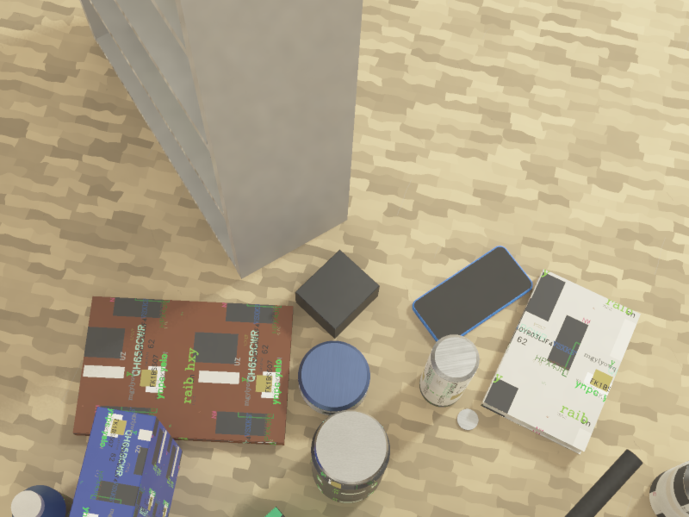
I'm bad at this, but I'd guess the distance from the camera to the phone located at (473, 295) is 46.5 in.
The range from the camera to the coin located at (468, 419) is 45.3 in.
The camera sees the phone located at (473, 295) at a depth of 47.3 in.
